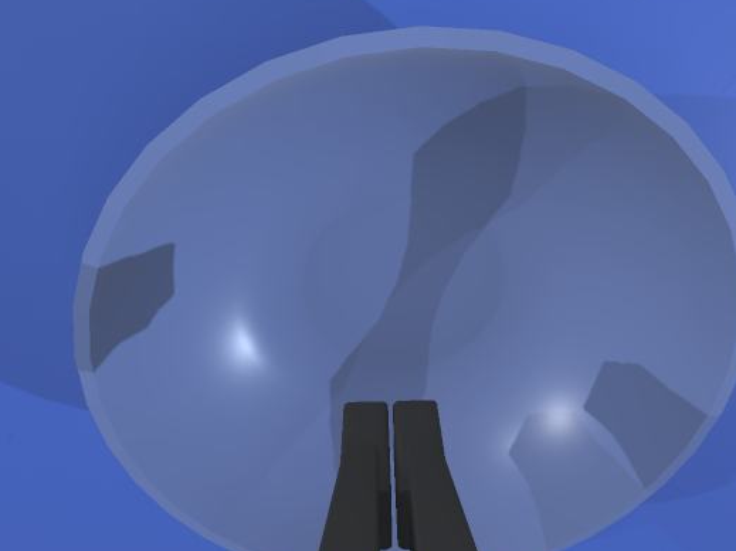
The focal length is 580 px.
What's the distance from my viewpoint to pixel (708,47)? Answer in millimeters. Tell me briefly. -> Estimated at 138 mm.
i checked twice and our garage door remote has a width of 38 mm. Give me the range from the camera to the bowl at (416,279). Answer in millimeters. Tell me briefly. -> 161 mm, roughly.
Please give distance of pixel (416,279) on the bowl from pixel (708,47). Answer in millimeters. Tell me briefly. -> About 90 mm, straight-line.
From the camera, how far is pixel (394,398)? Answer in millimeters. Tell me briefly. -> About 179 mm from the camera.
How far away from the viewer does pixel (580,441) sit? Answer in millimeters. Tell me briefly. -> 160 mm from the camera.
